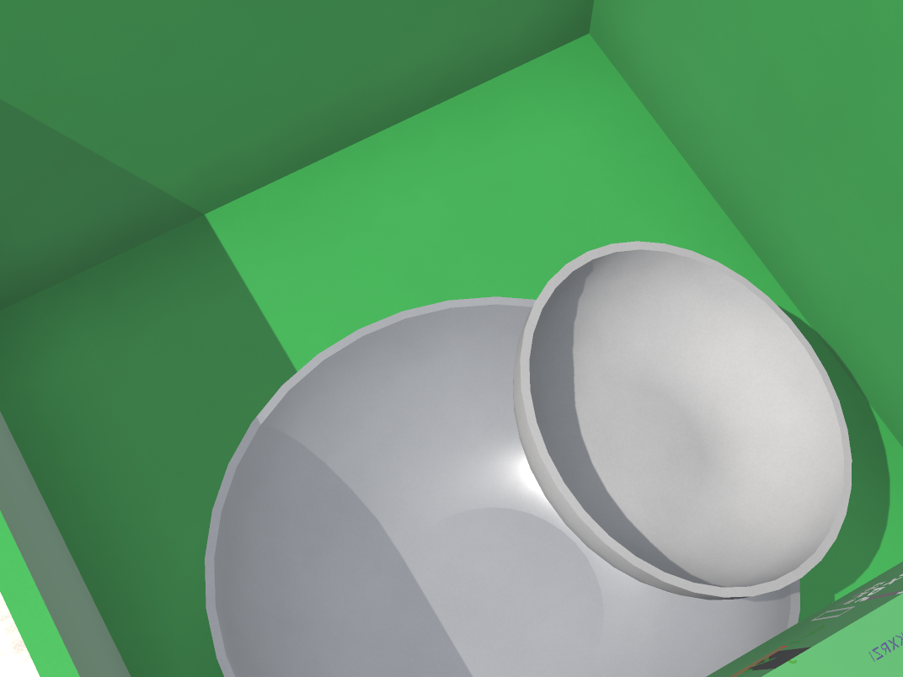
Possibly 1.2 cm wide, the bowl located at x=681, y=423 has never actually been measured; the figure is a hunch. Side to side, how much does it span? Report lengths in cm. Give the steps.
Depth: about 46.6 cm
Opposite edges: (544, 288), (818, 562)
Size in the image = sqrt((818 - 544)^2 + (562 - 288)^2) = 387 px
Focal length: about 1540 px
Real size = depth * size in the image / focal length = 46.6 * 387 / 1540 = 11.7 cm
